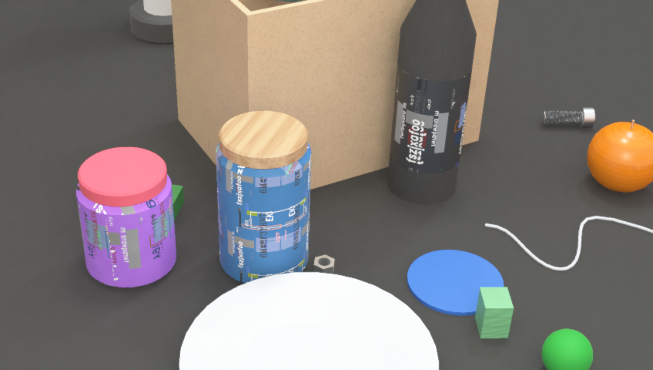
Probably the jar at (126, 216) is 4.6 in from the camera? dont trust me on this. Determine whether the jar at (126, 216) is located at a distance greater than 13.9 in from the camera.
Yep
